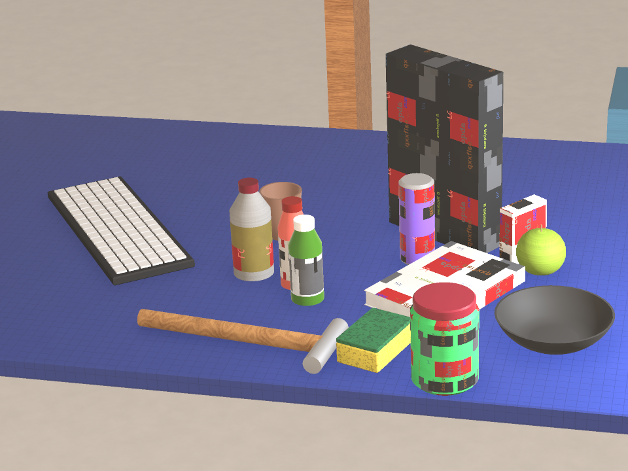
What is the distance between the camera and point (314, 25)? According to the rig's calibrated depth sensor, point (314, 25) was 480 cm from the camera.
480 cm.
